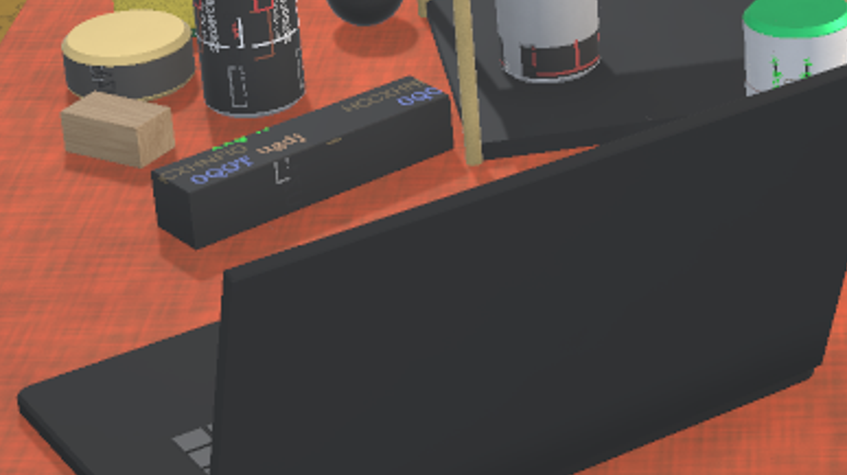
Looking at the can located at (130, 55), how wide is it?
0.08 metres

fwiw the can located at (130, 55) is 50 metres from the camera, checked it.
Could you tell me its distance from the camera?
That 50 metres doesn't fit this picture. I'd estimate 1.85 metres.

